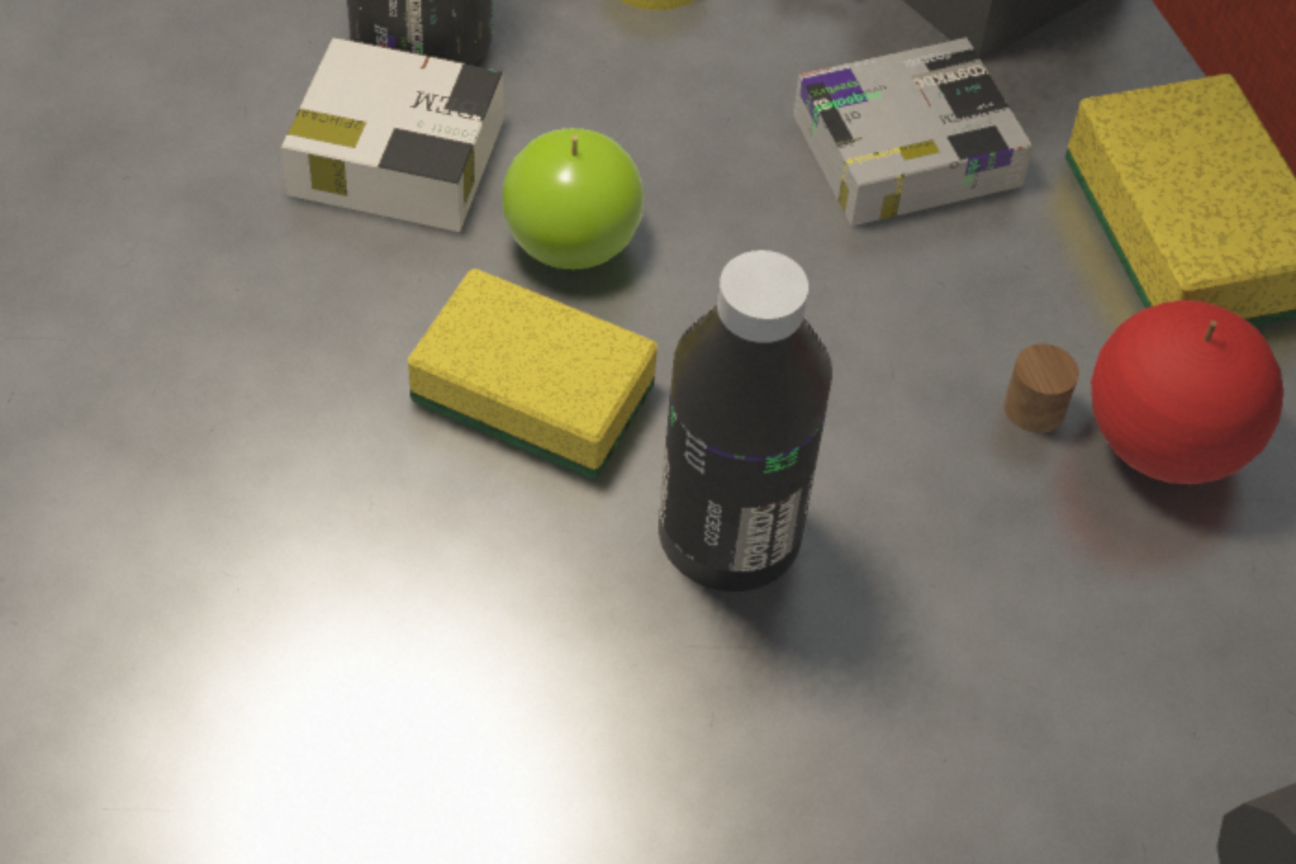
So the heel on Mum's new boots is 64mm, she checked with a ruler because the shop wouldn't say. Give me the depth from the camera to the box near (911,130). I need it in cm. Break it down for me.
Actual size ≈ 8.9 cm
Edges: (812, 153), (1007, 107)
Size in pixels = √((1007 − 812)² + (153 − 107)²) = 200 px
Focal length ≈ 2170 px
Distance = focal length × actual size / size in pixels = 2170 × 8.9 / 200 = 96.6 cm
